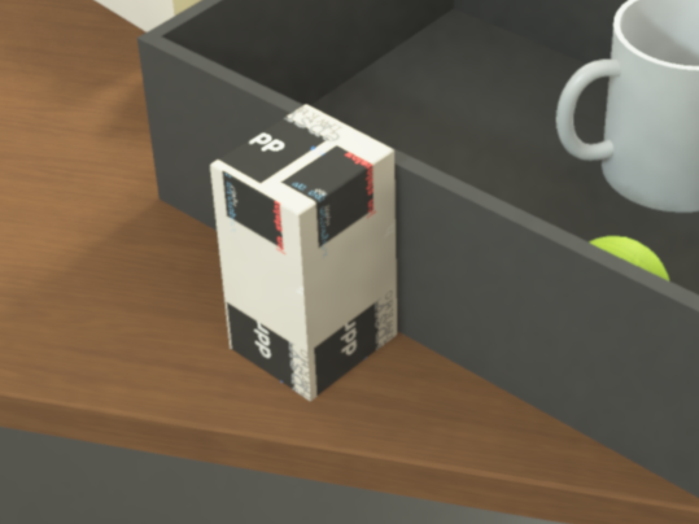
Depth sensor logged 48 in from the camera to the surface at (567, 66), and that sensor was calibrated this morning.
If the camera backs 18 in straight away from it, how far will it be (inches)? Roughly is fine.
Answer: 66 in.
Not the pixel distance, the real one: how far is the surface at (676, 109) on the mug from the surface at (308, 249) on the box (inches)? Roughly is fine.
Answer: 11 in.
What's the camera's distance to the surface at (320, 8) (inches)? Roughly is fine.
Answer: 45 in.
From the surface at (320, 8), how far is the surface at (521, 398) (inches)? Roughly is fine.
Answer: 14 in.
